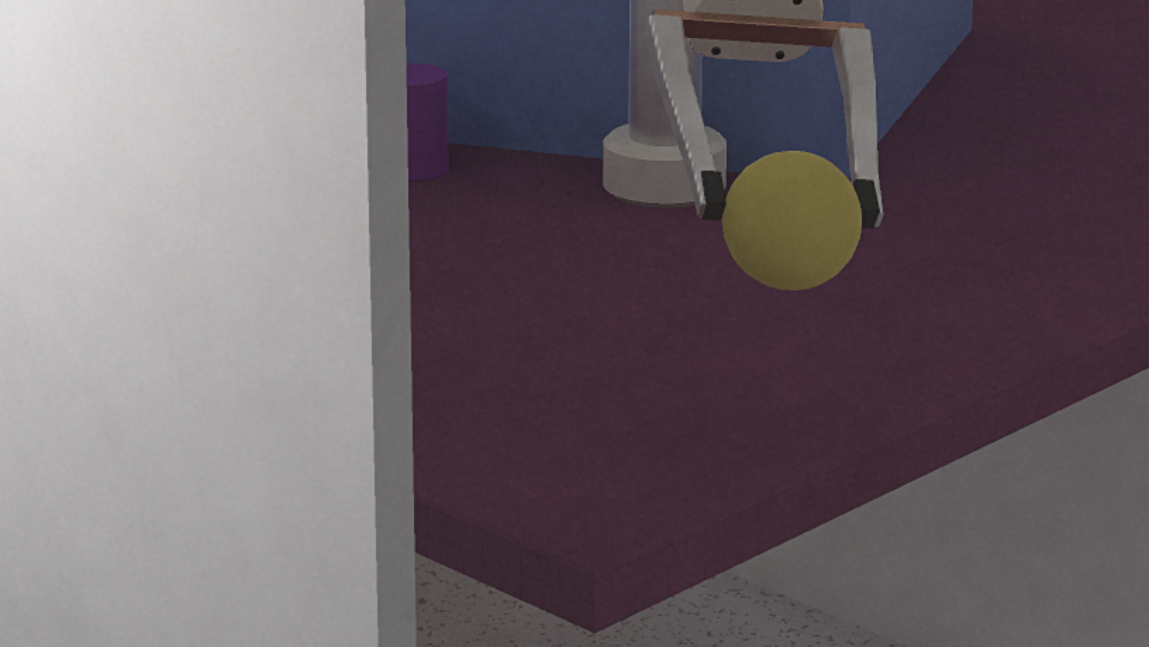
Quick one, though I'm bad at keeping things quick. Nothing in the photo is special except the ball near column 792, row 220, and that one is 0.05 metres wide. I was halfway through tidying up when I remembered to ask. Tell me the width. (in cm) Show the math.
True size = 5.0 cm (from the question)
Answer: 5.0 cm
